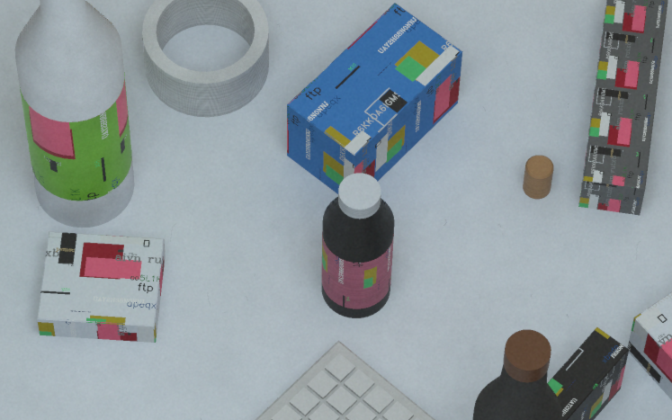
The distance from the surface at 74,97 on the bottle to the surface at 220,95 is 0.7 feet.
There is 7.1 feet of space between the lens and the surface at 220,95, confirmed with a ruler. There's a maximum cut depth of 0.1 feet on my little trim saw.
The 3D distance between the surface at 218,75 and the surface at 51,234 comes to 0.6 feet.
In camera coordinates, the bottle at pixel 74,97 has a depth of 6.5 feet.
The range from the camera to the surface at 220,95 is 7.1 feet.
